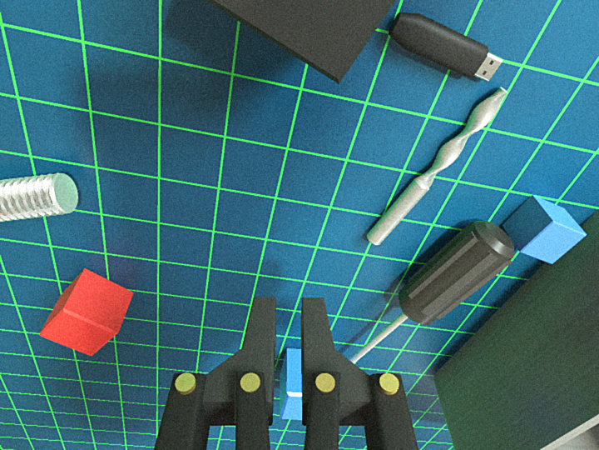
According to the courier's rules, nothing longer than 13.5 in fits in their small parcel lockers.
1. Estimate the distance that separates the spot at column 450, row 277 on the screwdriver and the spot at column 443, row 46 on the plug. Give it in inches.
3.8
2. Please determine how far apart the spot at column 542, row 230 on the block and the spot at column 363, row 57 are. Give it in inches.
3.9
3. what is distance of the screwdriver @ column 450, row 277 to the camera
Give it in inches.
7.1
